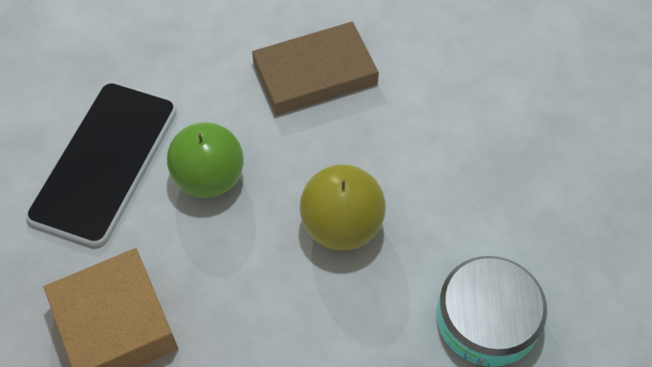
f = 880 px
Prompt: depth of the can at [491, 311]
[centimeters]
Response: 69.2 centimeters

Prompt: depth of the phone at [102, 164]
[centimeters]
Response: 79.1 centimeters

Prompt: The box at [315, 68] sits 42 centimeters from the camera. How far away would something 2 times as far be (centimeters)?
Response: 84 centimeters

